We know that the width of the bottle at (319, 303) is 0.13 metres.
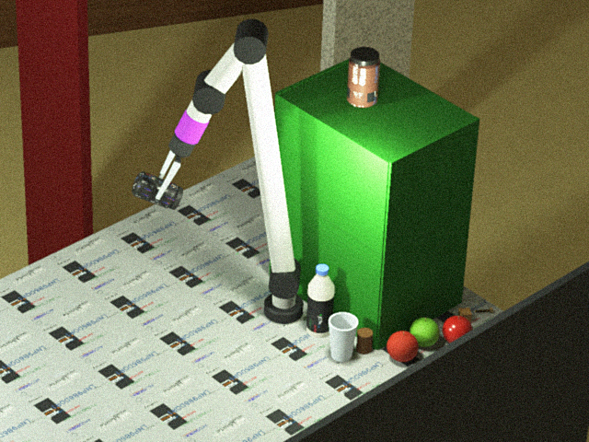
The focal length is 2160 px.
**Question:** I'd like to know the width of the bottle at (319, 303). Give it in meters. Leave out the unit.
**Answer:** 0.13

